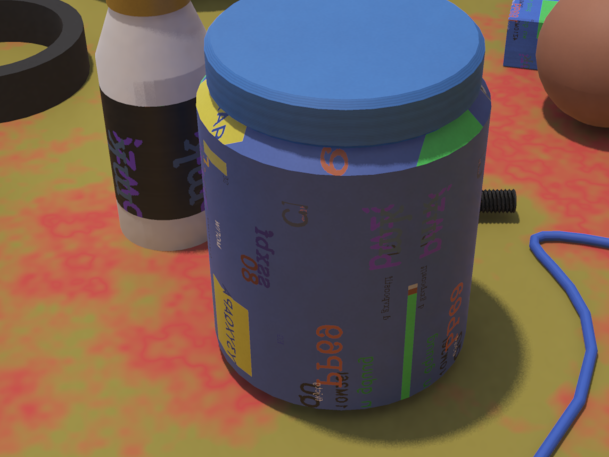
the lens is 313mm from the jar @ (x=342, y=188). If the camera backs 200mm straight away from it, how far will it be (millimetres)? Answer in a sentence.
It works out to 513mm.

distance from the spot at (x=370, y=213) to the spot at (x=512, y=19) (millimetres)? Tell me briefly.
Straight-line distance, the spot at (x=370, y=213) to the spot at (x=512, y=19): 295mm.

